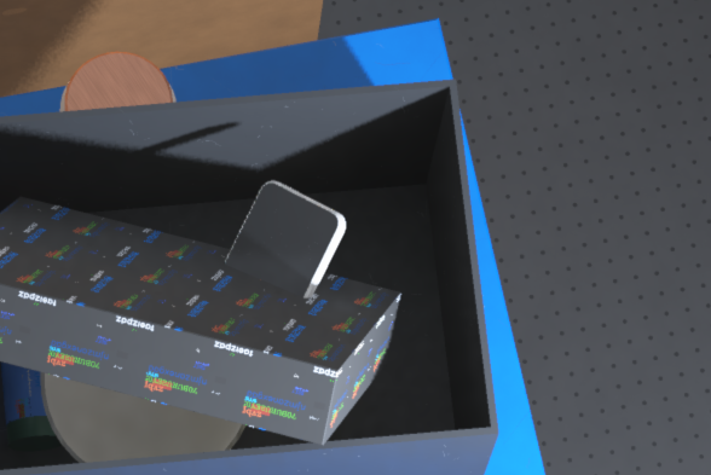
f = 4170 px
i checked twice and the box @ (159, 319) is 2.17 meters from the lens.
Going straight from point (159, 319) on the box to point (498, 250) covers 0.99 meters.
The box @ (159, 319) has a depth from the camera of 2.17 meters.
